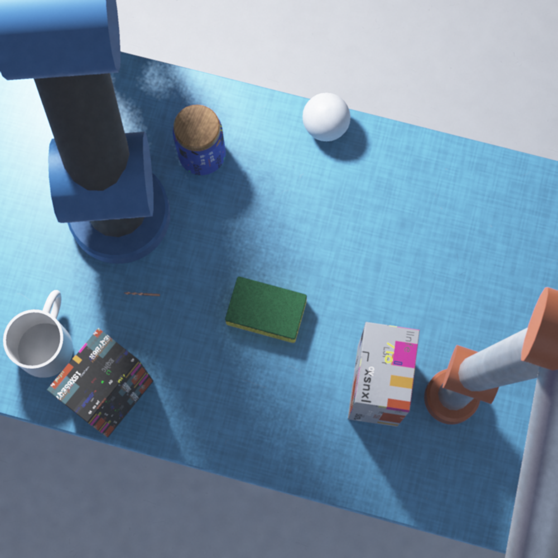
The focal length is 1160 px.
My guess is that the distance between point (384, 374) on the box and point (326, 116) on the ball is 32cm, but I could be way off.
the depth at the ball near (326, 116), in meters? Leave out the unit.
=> 1.58
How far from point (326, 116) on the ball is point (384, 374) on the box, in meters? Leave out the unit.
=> 0.39
